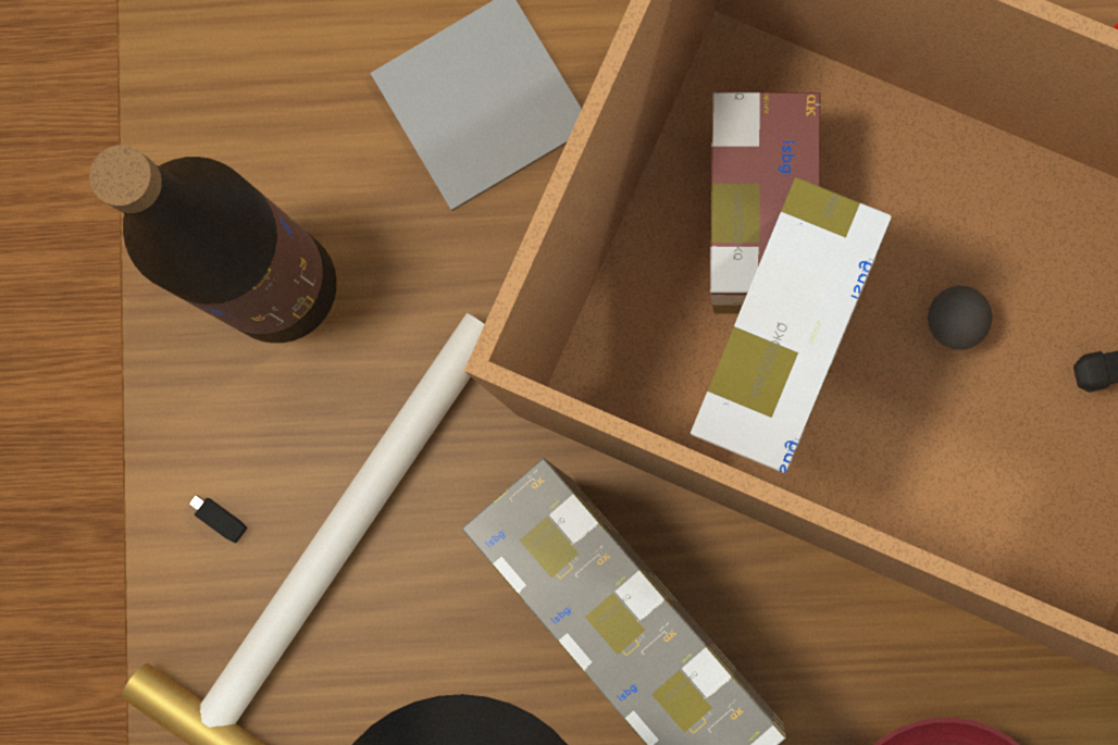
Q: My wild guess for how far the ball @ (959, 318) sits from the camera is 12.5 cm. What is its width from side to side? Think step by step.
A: Depth ≈ 116.2 cm
Endpoints: (937, 295), (982, 340)
Size in pixels = sqrt((982 - 937)^2 + (340 - 295)^2) = 64 px
Focal length ≈ 1890 px
True size = depth * size in pixels / focal length = 116.2 * 64 / 1890 = 3.9 cm
